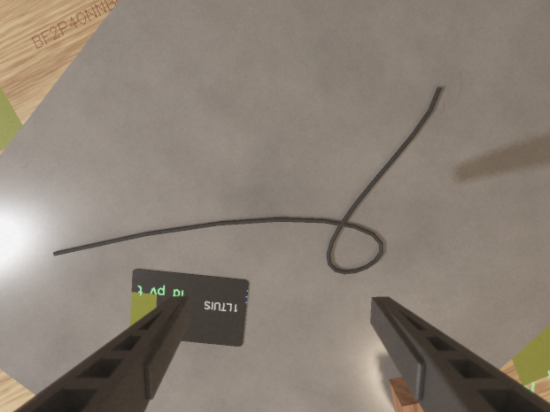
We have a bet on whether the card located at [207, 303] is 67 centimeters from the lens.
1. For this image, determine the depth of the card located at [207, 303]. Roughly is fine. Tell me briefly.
Roughly 25 centimeters.
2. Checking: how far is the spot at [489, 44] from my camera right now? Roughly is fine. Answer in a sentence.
Its depth is about 22 centimeters.
